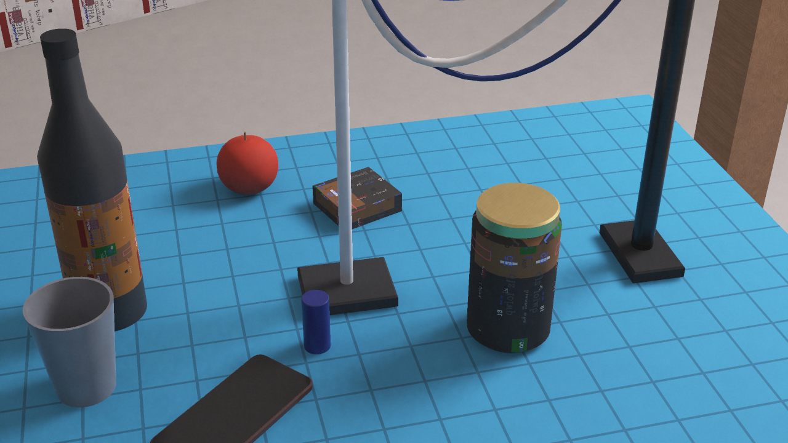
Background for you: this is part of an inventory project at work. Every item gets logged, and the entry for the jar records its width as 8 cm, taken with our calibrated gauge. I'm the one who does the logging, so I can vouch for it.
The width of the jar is 8 cm.
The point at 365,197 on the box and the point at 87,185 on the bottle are 35 cm apart.
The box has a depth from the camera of 119 cm.
